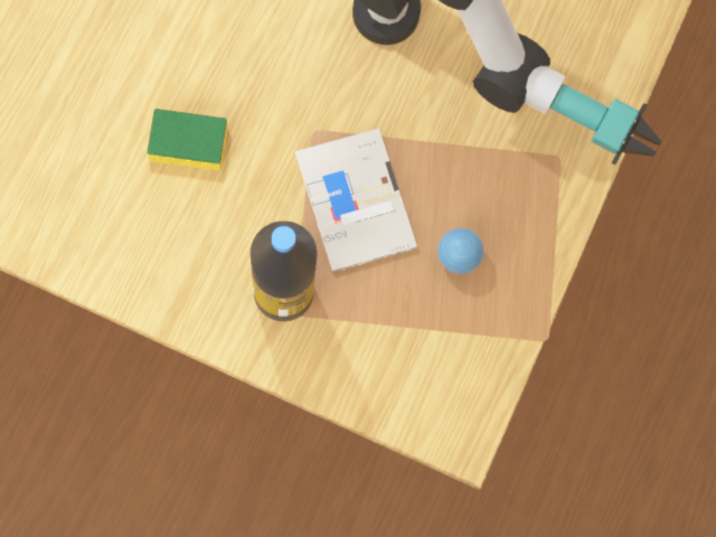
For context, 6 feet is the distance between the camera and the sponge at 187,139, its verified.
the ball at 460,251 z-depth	5.9 feet.
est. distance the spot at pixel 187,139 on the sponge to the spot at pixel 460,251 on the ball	1.1 feet.
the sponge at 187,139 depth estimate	6 feet.
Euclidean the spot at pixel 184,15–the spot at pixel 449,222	1.4 feet.
